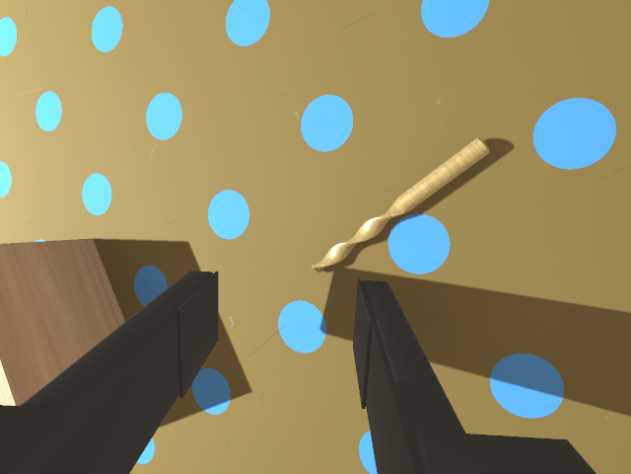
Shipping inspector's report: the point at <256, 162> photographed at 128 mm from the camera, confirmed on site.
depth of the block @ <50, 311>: 132 mm
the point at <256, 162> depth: 128 mm
